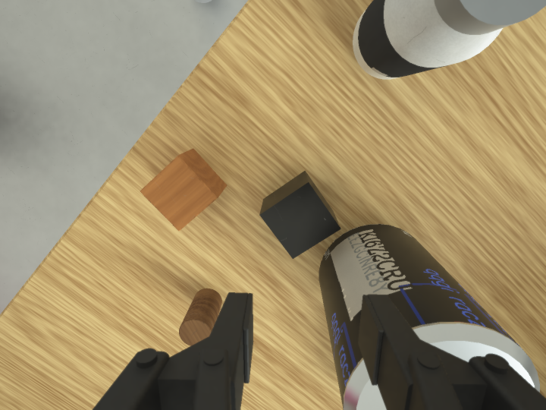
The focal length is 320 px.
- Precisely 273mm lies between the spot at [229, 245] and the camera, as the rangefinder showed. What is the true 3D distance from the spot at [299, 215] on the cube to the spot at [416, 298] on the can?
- roughly 90mm
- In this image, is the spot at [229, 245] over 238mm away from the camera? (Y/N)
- Y
